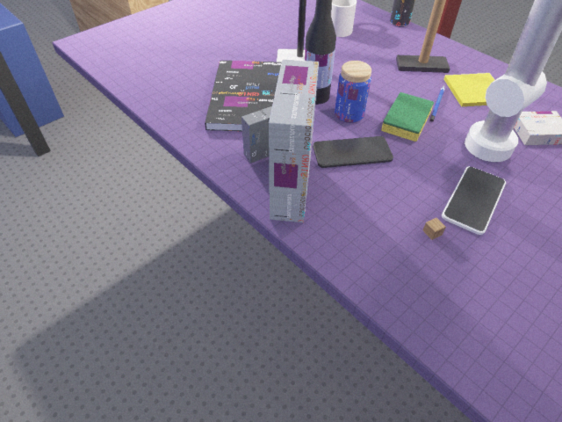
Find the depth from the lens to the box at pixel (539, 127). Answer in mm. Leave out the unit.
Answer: 854
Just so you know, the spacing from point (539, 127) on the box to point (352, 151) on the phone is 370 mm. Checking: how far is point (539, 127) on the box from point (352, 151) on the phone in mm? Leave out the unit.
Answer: 370
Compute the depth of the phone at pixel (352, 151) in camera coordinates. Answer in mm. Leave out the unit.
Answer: 823
